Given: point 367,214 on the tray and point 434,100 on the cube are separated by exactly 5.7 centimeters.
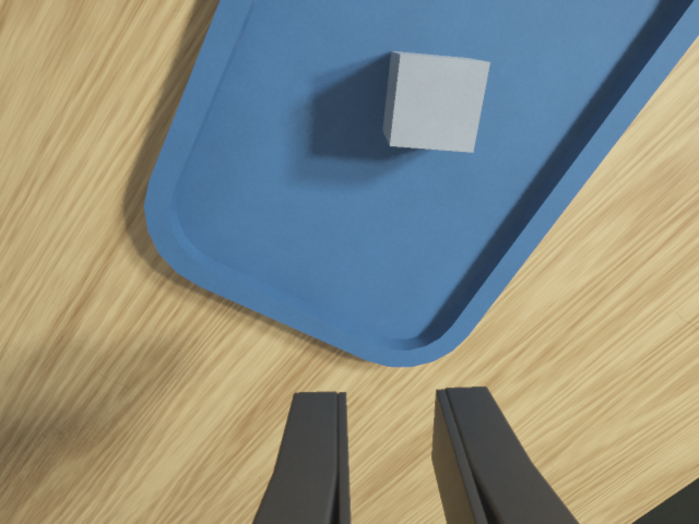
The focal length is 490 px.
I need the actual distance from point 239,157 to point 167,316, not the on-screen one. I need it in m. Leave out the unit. 0.081
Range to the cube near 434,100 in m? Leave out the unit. 0.152
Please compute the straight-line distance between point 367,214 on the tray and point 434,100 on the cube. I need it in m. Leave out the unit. 0.057
